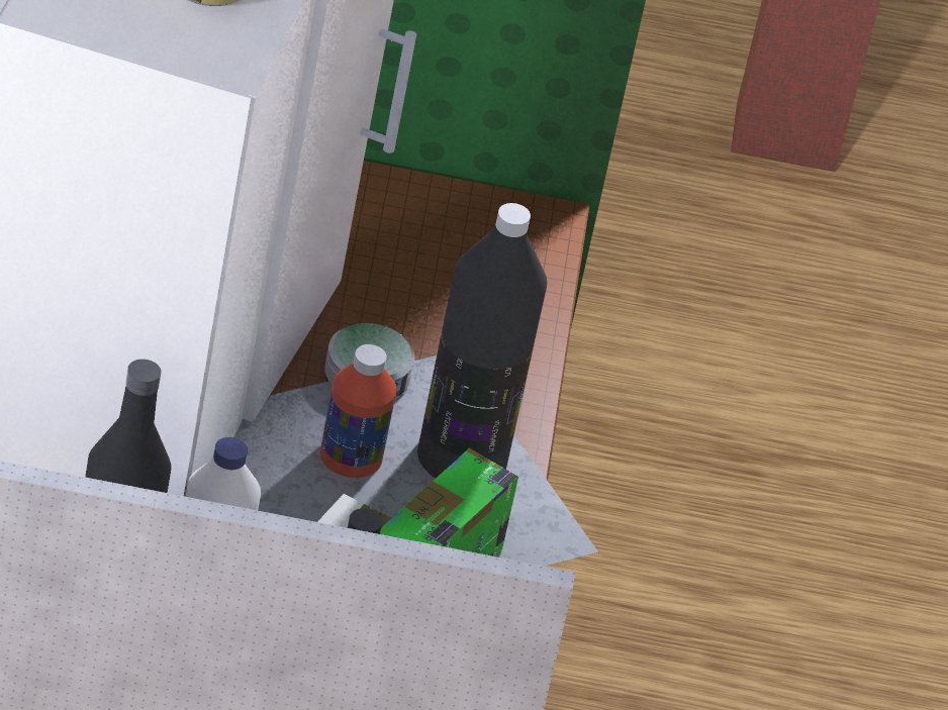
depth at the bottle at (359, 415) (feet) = 17.4
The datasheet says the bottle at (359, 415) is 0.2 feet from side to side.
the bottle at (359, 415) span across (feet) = 0.2
